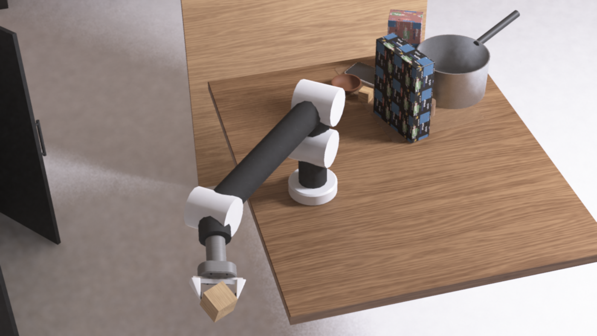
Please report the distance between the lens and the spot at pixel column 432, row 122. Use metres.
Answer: 2.78 m or so.
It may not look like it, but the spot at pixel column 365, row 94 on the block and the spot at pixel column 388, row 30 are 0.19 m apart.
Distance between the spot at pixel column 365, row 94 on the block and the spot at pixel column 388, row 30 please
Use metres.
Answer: That's given as 0.19 m.
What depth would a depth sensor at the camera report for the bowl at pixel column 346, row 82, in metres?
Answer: That's 2.86 m.
